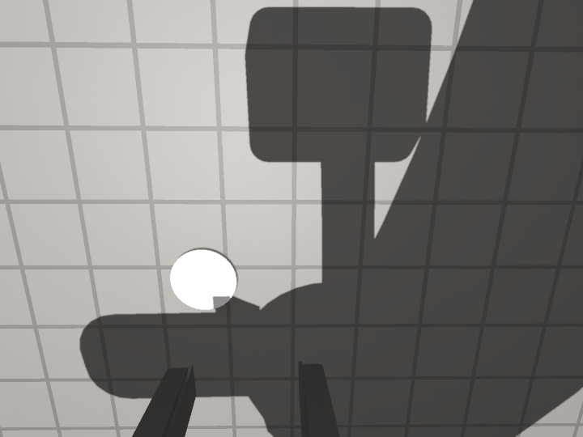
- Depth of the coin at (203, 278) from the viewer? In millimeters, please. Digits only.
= 129
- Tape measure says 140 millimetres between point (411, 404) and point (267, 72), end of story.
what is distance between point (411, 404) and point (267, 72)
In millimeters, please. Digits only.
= 140
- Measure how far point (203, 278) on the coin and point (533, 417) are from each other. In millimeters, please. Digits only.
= 149
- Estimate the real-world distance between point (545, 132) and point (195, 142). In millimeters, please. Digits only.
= 115
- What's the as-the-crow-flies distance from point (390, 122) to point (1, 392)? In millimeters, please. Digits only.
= 182
